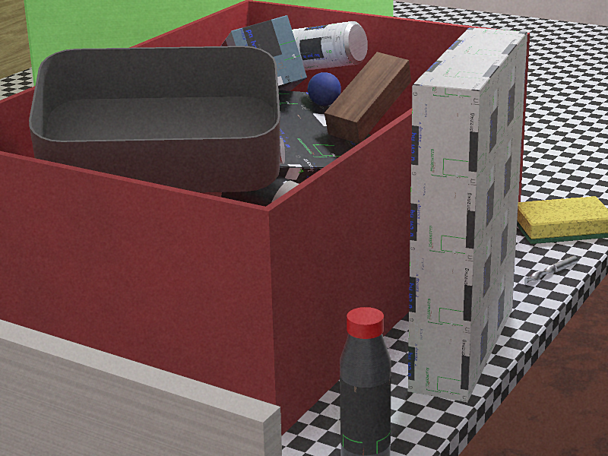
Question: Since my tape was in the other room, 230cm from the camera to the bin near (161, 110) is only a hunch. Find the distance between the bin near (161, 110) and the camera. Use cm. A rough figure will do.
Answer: approx. 129cm

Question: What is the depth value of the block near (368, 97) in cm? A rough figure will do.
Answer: approx. 139cm

